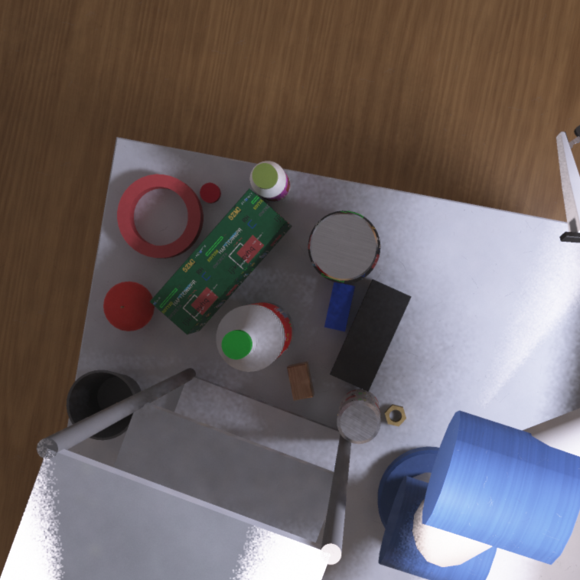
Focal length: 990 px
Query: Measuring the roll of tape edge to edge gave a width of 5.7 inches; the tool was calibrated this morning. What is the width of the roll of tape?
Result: 5.7 inches
